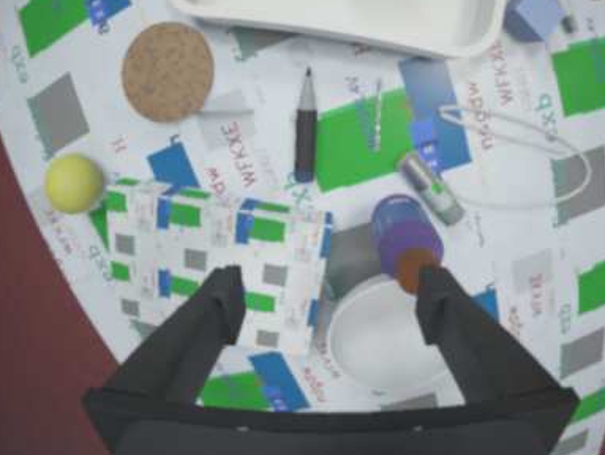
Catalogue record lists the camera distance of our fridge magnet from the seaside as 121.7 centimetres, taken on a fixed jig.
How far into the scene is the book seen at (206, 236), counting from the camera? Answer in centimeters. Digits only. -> 31.2
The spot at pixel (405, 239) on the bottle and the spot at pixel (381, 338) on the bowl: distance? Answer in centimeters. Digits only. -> 16.2
